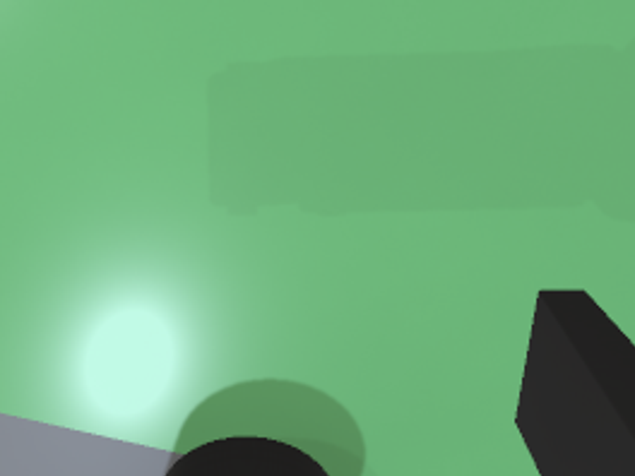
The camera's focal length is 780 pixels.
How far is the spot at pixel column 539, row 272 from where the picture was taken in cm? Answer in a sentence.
It's about 15.6 centimeters away.
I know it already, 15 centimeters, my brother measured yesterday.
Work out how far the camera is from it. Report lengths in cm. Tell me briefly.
15 centimeters, going by the figure you gave.
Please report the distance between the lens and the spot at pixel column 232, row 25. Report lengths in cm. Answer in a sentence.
It's 12.6 centimeters away.
